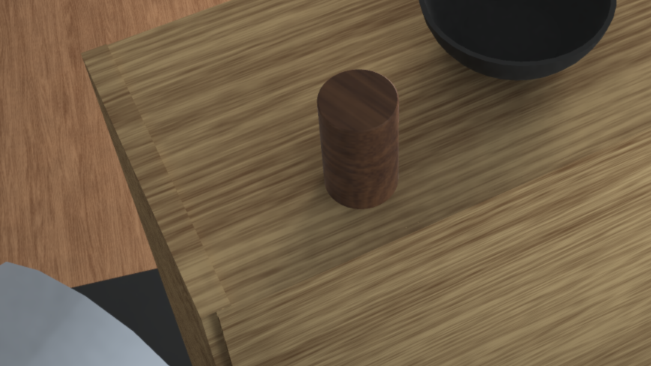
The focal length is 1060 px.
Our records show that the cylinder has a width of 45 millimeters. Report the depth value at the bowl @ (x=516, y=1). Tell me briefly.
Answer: 741 millimeters from the camera.
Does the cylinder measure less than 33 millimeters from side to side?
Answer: No
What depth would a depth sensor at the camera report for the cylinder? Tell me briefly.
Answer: It's 588 millimeters away.
